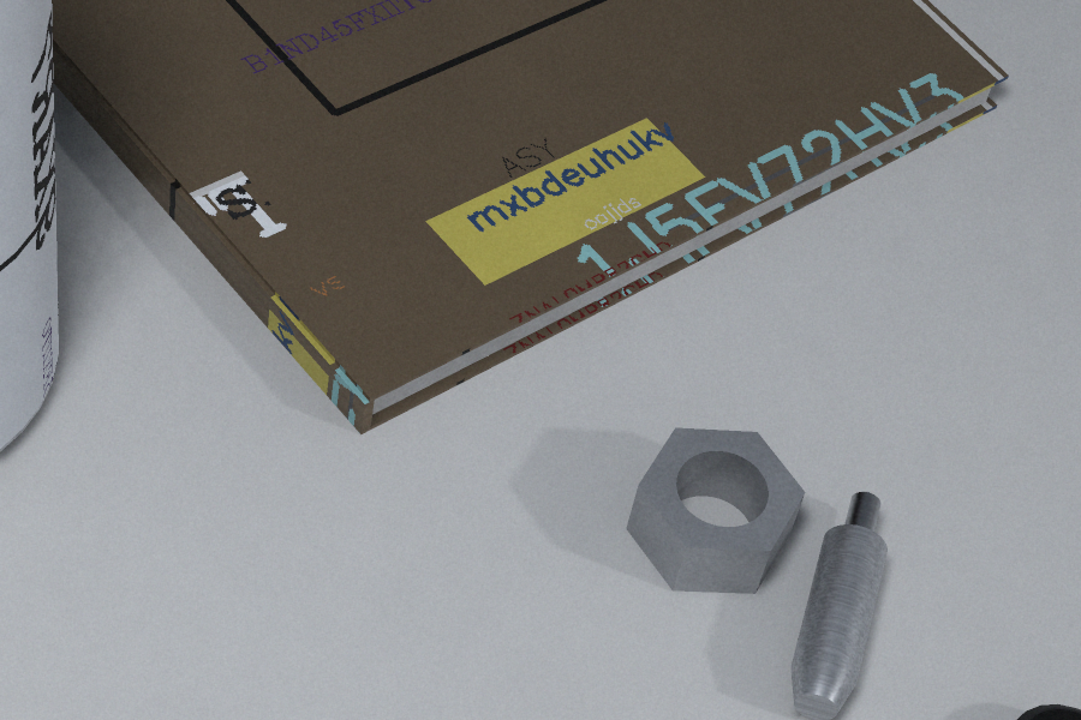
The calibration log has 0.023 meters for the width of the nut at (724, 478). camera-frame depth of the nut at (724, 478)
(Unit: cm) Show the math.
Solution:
Actual size = 2.3 cm (given)
Edge pixels: (647, 472), (780, 549)
Size in pixels = sqrt((780 - 647)**2 + (549 - 472)**2) = 154 px
Focal length ~ 2540 px
Distance from the camera = focal length * actual size / size in pixels = 2540 * 2.3 / 154 = 37.9 cm
